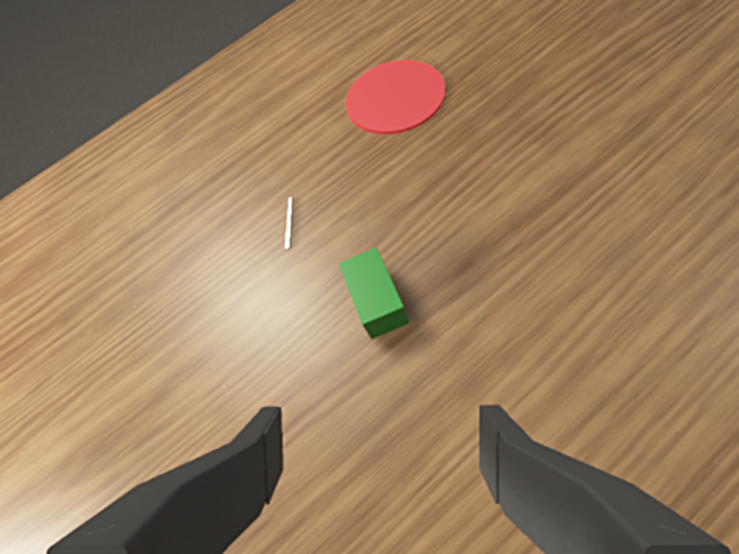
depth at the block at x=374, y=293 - 0.275 m
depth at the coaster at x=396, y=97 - 0.397 m
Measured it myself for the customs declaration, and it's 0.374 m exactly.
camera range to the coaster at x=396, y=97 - 0.374 m
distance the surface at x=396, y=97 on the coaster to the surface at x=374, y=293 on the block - 0.213 m
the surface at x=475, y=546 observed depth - 0.215 m
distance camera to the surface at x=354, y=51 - 0.423 m
